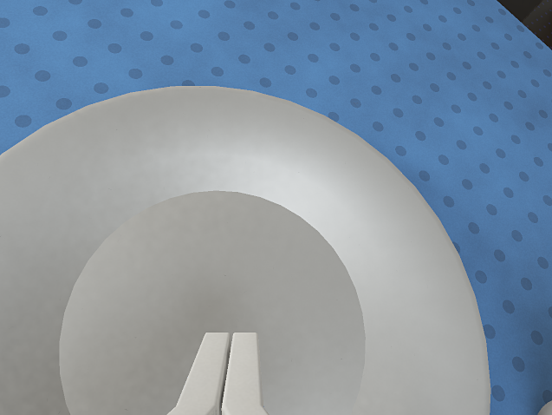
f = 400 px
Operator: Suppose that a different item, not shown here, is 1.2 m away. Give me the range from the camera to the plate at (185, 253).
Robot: 0.167 m
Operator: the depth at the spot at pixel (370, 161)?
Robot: 0.19 m
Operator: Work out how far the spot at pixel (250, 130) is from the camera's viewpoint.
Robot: 0.187 m
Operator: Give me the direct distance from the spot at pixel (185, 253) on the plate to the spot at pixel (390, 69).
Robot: 0.172 m
